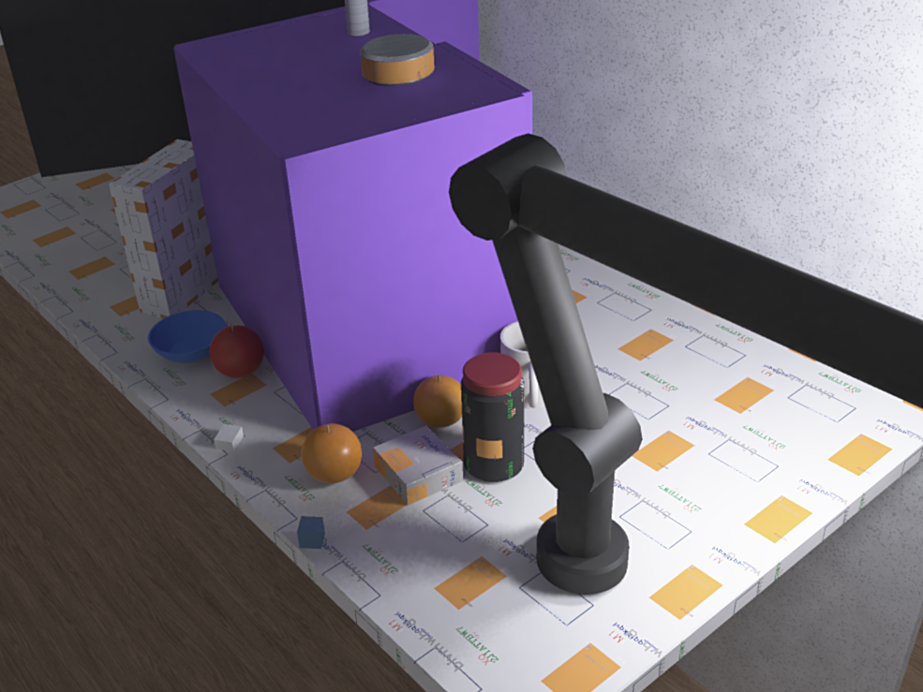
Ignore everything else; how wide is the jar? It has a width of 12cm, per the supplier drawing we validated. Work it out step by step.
Real size ≈ 12.0 cm (your figure)
Answer: 12.0 cm
